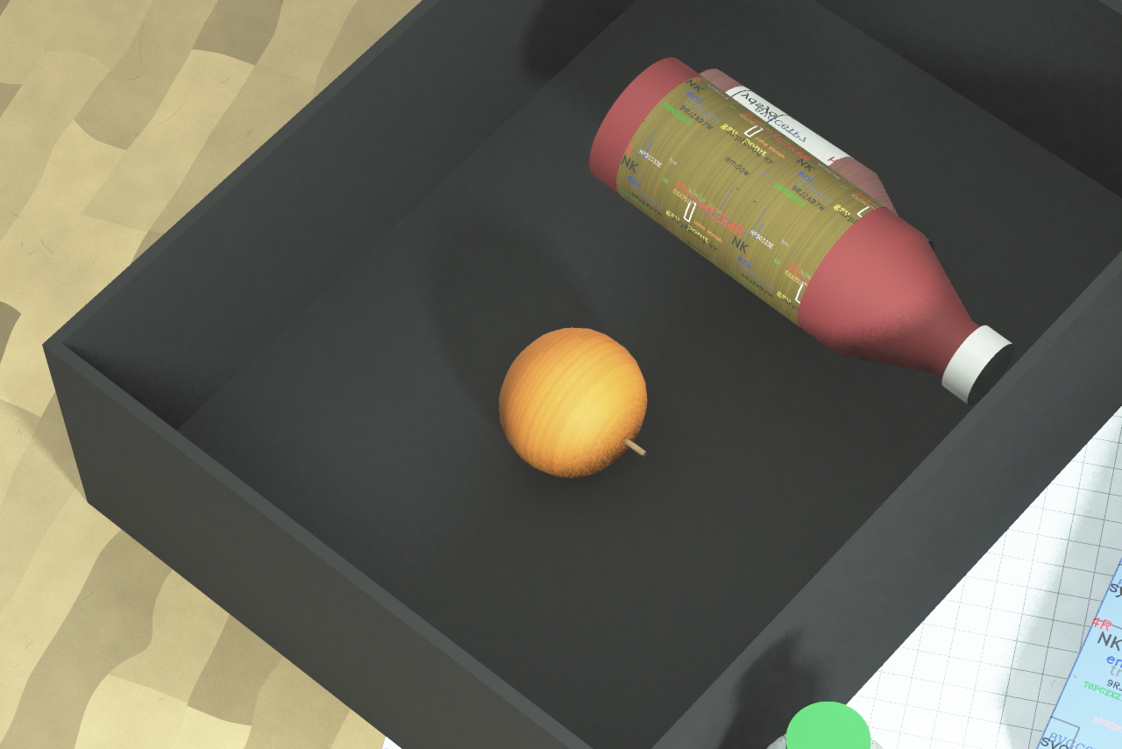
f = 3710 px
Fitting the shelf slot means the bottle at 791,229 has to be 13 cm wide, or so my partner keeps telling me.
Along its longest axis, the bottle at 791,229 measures 19 cm.
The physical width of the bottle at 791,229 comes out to 6 cm.
